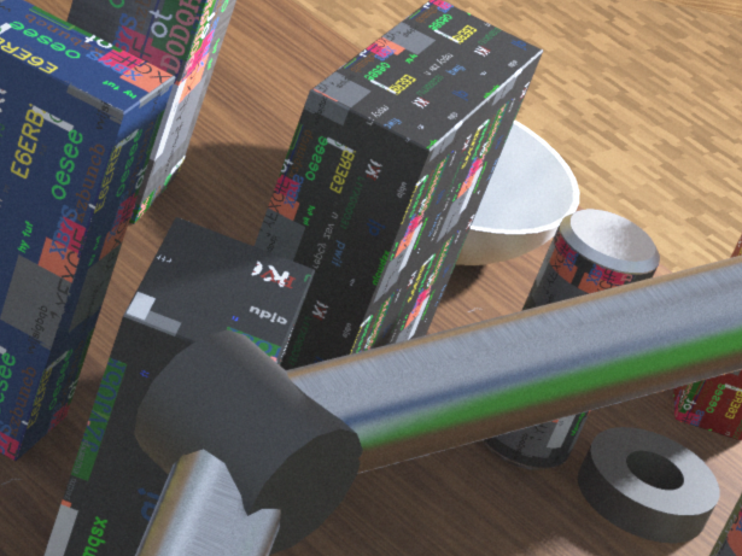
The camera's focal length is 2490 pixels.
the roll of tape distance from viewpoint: 1.27 metres.
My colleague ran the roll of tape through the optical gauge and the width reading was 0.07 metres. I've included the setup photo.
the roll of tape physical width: 0.07 metres.
